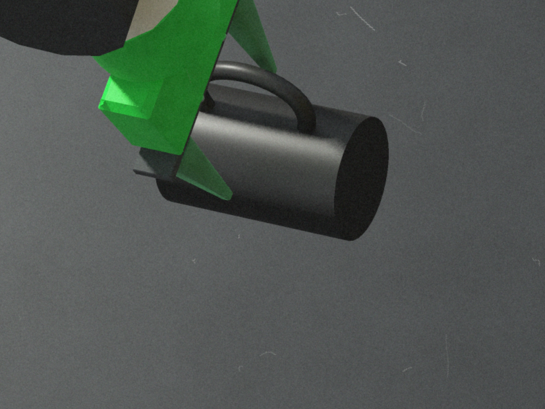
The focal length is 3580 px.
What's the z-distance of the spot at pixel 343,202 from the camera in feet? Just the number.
6.1

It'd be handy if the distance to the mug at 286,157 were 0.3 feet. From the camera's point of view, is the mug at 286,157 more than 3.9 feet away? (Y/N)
Y.

